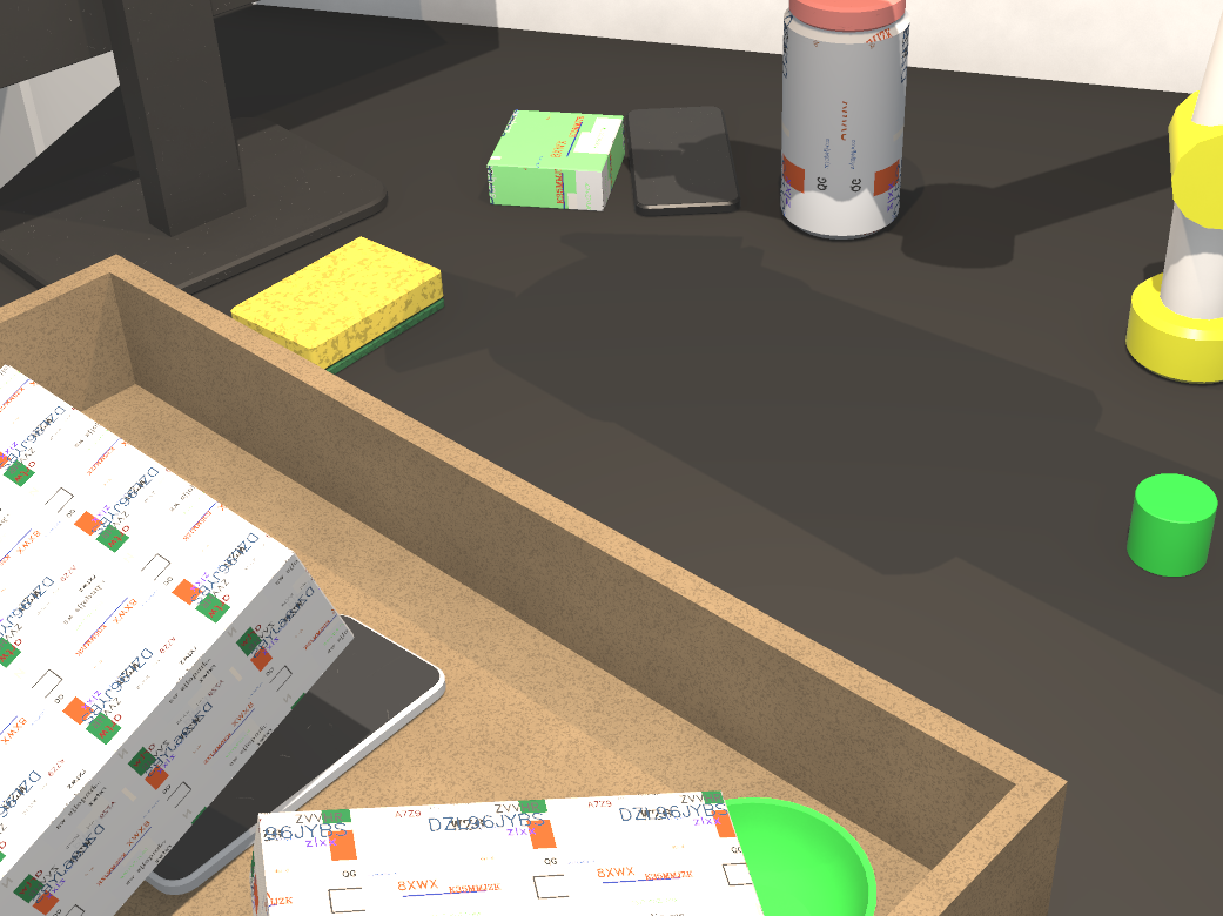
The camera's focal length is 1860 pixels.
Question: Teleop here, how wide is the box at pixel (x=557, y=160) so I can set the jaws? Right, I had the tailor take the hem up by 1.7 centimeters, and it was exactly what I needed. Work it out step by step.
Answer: Distance from the camera ≈ 119.9 cm
Opposite edges: (492, 156), (621, 164)
Apparent size = √((621 - 492)² + (164 - 156)²) = 129 px
True size = distance from the camera × apparent size / focal length = 119.9 × 129 / 1860 = 8.3 cm
